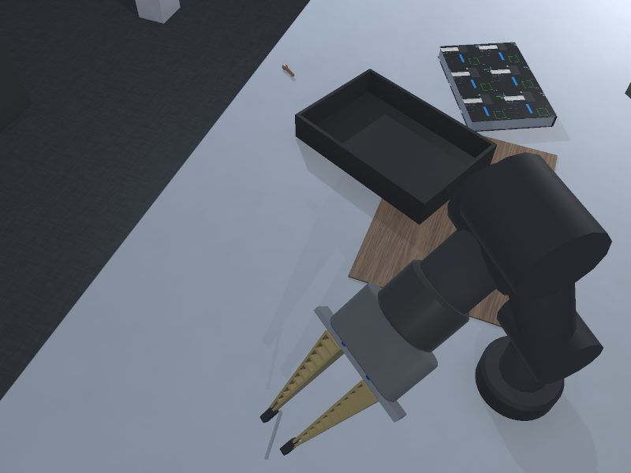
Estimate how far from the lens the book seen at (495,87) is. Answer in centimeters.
98.8 cm

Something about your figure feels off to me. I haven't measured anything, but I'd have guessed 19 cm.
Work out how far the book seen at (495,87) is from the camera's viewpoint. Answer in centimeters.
98.8 cm

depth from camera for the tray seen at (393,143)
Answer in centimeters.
92.2 cm

